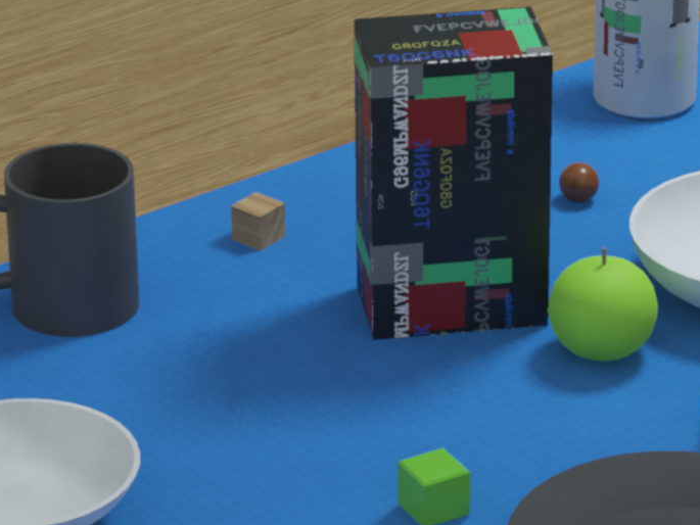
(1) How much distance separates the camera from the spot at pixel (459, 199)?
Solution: 2.13 meters
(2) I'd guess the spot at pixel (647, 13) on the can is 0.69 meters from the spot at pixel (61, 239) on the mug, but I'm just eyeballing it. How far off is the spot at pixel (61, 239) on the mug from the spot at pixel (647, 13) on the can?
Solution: 0.44 meters
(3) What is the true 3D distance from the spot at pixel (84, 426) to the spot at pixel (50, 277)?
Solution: 0.14 meters
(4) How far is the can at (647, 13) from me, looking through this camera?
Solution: 2.37 meters
